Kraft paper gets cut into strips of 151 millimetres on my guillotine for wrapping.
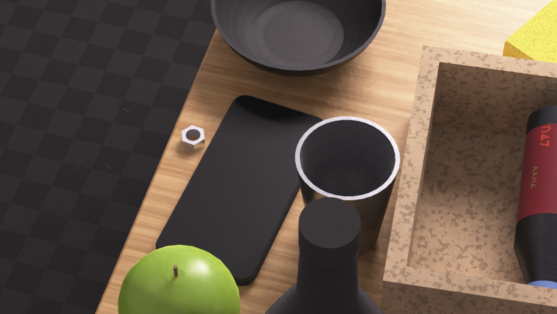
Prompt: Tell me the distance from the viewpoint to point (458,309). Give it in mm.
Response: 1046

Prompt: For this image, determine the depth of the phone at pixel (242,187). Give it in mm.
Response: 1163

